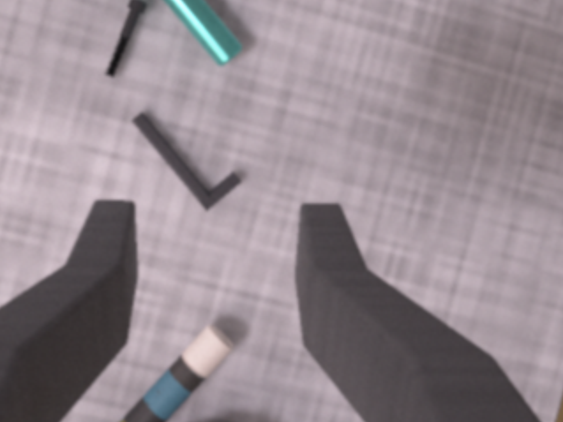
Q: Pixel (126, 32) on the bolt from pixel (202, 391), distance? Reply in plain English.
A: A string stretched from pixel (126, 32) on the bolt to pixel (202, 391) would measure 12.8 cm.
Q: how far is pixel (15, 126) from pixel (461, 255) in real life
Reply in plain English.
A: Going straight from pixel (461, 255) to pixel (15, 126) covers 16.6 cm.
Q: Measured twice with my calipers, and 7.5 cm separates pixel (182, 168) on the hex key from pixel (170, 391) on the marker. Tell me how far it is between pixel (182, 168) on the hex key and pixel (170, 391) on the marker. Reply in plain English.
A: Taking depth into account, pixel (182, 168) on the hex key and pixel (170, 391) on the marker are 7.5 cm apart.
